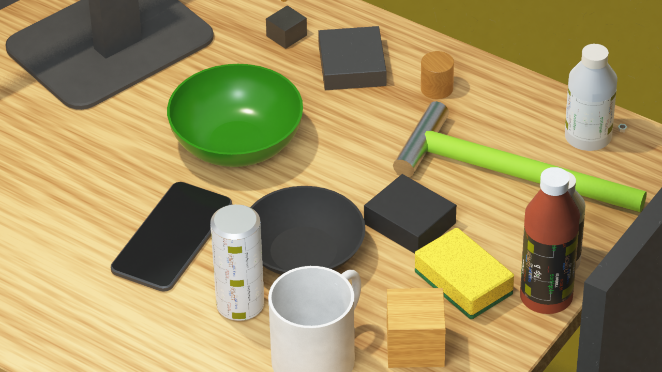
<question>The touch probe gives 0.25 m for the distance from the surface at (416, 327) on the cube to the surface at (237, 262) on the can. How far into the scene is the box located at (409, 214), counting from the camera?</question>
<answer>3.23 m</answer>
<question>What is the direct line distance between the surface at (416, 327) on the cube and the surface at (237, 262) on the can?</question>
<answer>0.25 m</answer>
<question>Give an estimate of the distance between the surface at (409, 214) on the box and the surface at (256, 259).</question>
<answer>0.27 m</answer>
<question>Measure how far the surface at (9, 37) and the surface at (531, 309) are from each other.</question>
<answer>0.95 m</answer>
